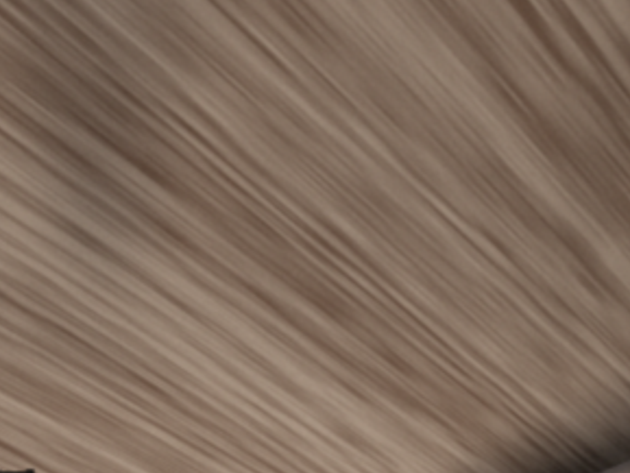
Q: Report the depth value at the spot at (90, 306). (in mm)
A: 113
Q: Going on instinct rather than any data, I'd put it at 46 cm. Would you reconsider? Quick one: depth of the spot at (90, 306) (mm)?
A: 113
